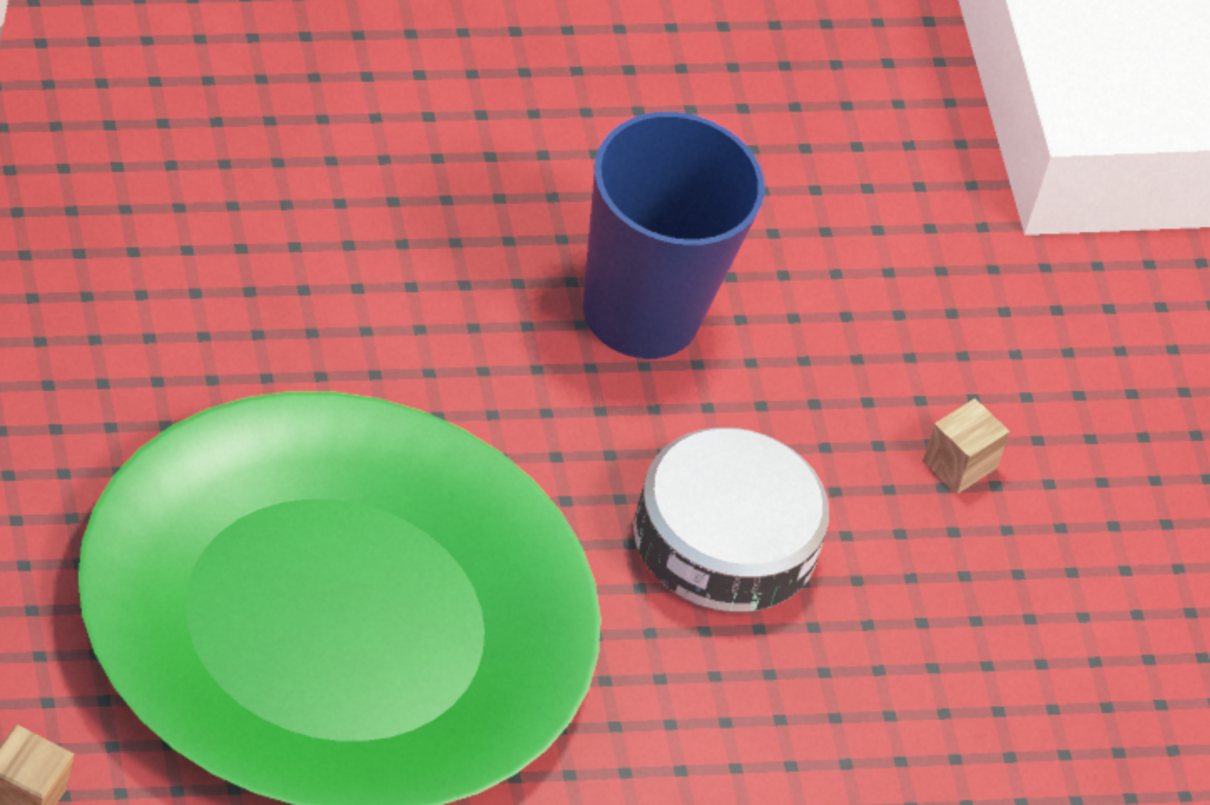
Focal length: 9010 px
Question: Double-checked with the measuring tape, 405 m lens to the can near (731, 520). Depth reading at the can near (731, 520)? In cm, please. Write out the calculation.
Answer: 405 m can't be right, so I'll go by the picture.
Real size ≈ 8.3 cm
Edge pixels: (642, 494), (820, 545)
Apparent size = √((820 - 642)² + (545 - 494)²) = 185 px
Distance from the camera = focal length · real size / apparent size = 9010 · 8.3 / 185 = 404.2 cm
